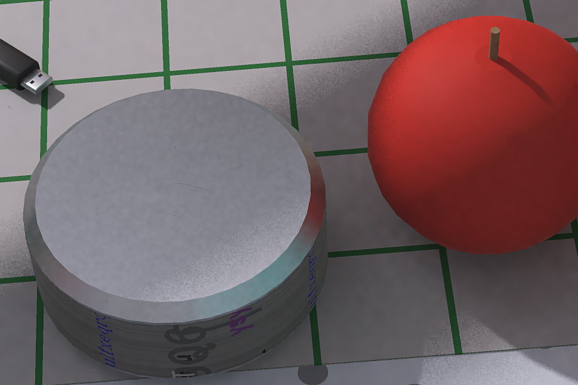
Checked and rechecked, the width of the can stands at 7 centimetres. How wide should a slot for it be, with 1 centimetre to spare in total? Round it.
8 centimetres
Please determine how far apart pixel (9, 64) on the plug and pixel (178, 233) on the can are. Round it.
10 centimetres
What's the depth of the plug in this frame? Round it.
48 centimetres
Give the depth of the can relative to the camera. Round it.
41 centimetres
